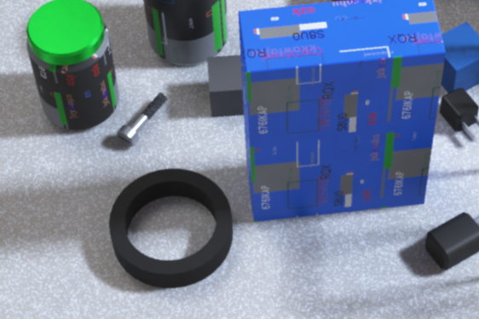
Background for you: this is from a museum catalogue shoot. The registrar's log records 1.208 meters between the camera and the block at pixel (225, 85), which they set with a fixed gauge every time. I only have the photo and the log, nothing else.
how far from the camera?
1.208 meters.
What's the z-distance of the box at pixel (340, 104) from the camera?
1.047 meters.
